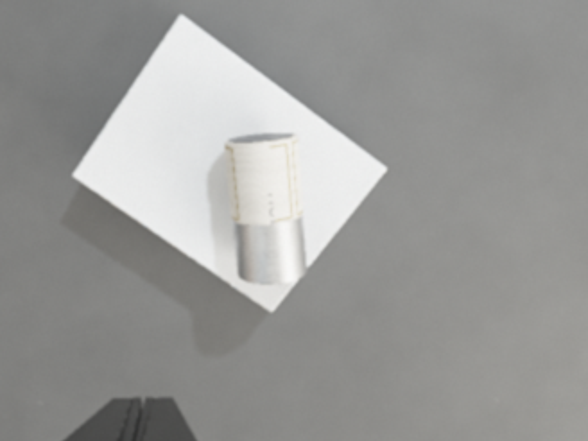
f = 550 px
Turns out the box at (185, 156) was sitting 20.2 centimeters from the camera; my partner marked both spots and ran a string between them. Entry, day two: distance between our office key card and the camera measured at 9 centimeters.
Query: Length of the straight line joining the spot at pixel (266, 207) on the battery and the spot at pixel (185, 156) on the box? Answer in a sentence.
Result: The vector from the spot at pixel (266, 207) on the battery to the spot at pixel (185, 156) on the box has a length of 4.1 centimeters.
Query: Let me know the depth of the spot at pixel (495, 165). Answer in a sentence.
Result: The z-distance from the camera to the spot at pixel (495, 165) is 24.6 centimeters.
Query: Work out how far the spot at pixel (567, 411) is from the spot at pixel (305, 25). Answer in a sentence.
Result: As the crow flies, the spot at pixel (567, 411) to the spot at pixel (305, 25) is 21.9 centimeters.
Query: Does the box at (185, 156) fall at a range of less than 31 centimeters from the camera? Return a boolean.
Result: True
